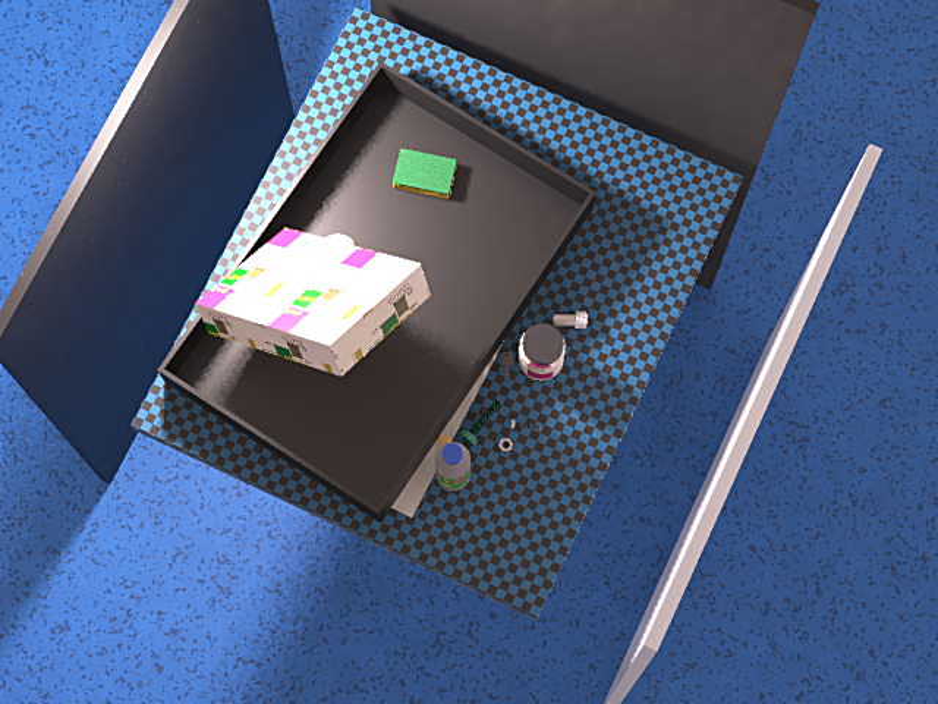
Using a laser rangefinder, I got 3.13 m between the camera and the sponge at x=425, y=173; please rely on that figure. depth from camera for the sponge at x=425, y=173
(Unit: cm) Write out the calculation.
Depth ≈ 313.0 cm (from the question)
No estimate is needed, so the answer is 313.0 cm.
